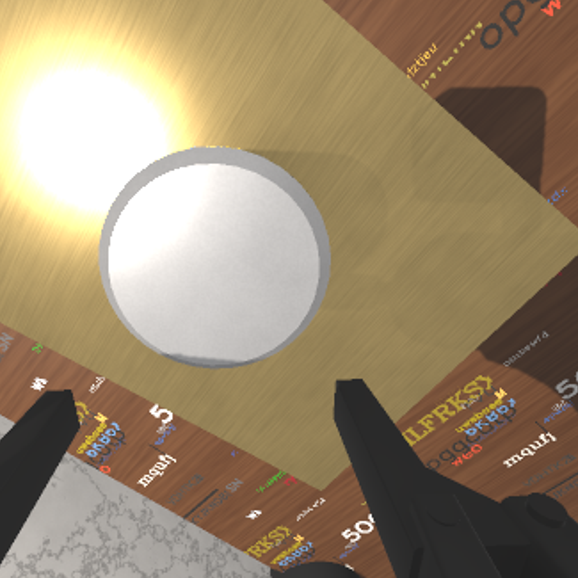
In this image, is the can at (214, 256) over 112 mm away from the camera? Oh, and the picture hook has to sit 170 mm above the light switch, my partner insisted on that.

nope

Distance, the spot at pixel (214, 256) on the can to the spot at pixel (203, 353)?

30 mm

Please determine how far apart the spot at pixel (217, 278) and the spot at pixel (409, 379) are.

215 mm

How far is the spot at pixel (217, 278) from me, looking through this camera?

96 mm

